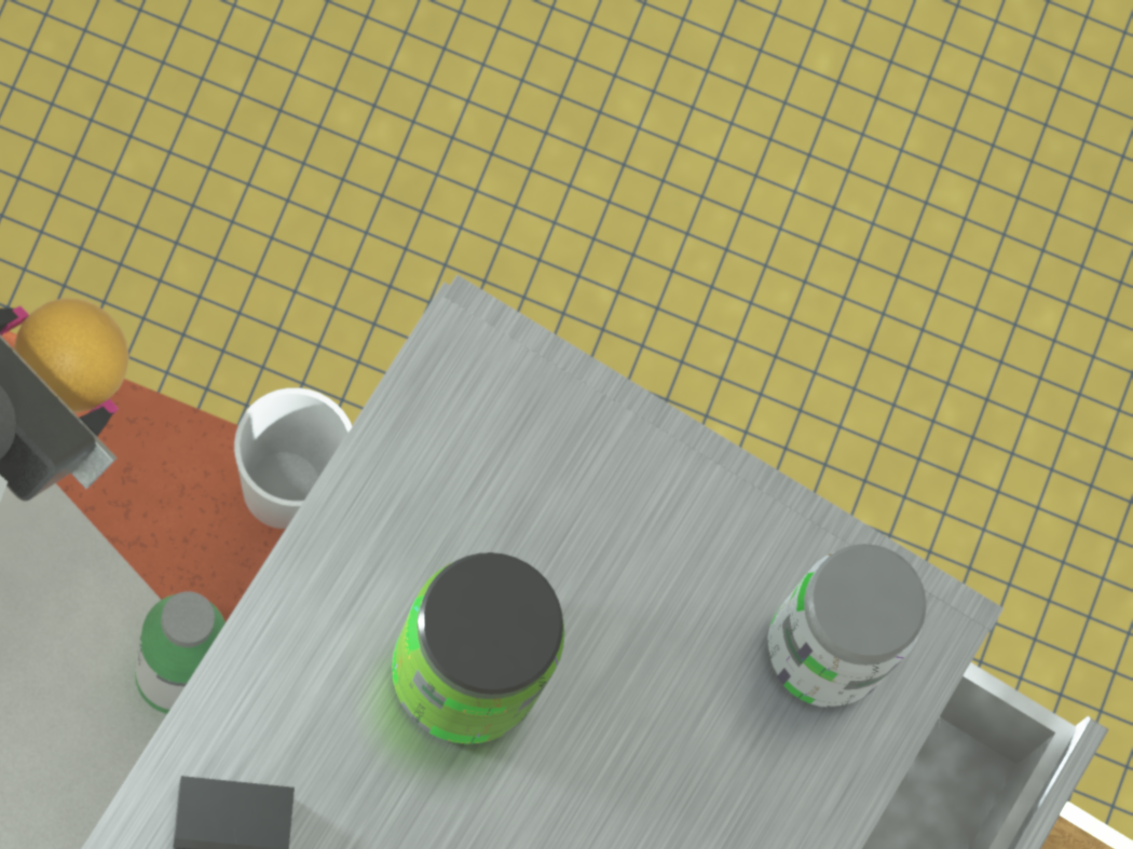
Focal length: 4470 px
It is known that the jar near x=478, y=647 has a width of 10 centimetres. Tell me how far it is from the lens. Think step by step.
Real size = 10.0 cm (as stated)
Opposite edges: (408, 613), (547, 682)
Size in pixels = sqrt((547 - 408)^2 + (682 - 613)^2) = 155 px
Distance = focal length * real size / size in pixels = 4470 * 10.0 / 155 = 288.4 cm
